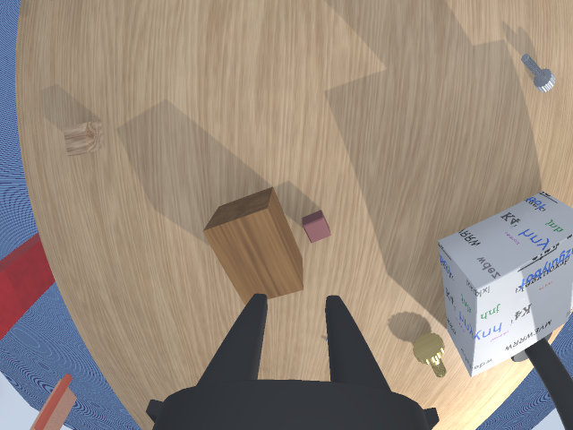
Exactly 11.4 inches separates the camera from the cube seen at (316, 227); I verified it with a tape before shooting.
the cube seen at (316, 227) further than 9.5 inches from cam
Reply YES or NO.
YES

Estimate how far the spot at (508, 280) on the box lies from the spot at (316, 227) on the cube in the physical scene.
The Euclidean distance from the spot at (316, 227) on the cube to the spot at (508, 280) on the box measures 8.4 inches.

